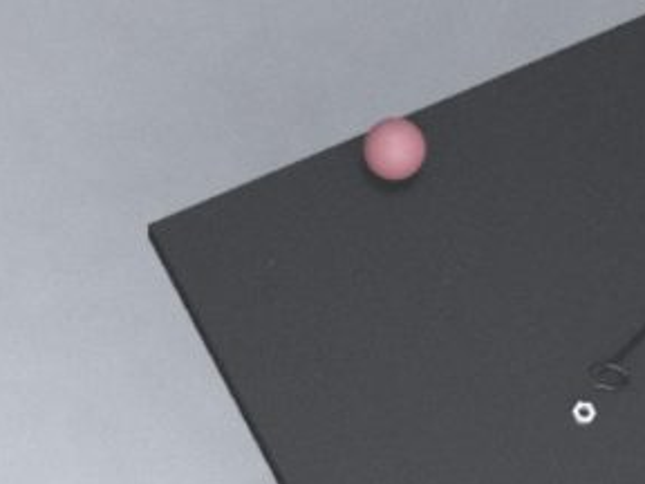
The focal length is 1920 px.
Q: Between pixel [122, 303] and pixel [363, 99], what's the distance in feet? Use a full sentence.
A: Taking depth into account, pixel [122, 303] and pixel [363, 99] are 1.5 feet apart.
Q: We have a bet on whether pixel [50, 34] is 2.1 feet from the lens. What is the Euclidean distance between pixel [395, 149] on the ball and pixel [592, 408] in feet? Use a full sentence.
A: Taking depth into account, pixel [395, 149] on the ball and pixel [592, 408] are 0.9 feet apart.
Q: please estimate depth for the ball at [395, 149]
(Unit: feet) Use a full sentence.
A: The ball at [395, 149] has a depth from the camera of 5.4 feet.
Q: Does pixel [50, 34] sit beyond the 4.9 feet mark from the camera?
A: yep
